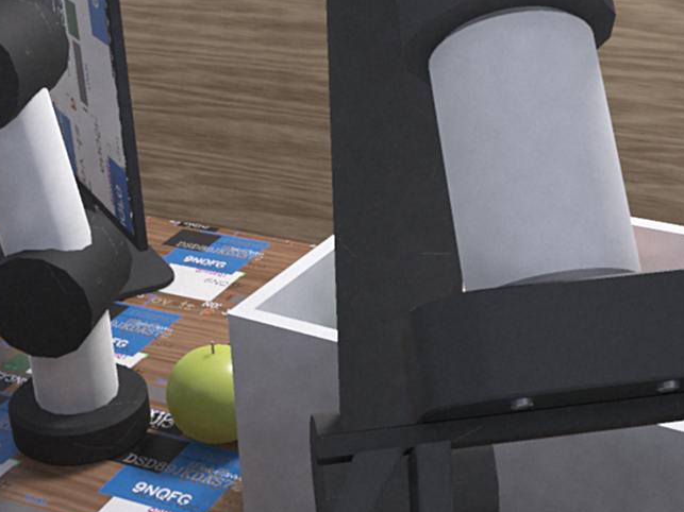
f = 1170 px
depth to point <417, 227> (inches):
18.6
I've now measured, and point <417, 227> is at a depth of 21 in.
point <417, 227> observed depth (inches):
21
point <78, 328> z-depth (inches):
37.3
